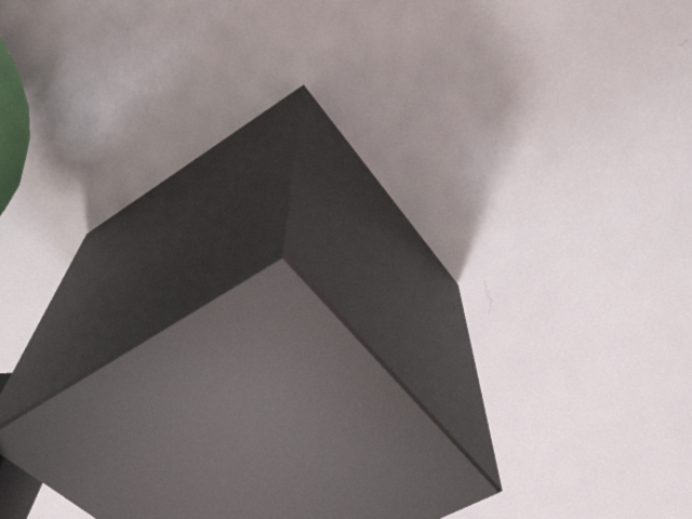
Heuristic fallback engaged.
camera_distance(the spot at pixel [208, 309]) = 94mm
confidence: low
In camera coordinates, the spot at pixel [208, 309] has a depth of 79mm.
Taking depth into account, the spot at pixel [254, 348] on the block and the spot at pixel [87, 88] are 56mm apart.
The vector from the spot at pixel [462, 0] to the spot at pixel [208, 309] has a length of 60mm.
